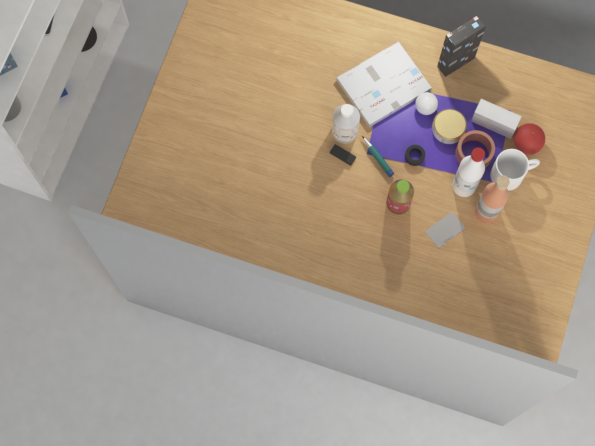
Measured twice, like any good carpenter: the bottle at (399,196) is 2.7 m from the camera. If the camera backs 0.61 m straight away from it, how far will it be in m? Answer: 3.31
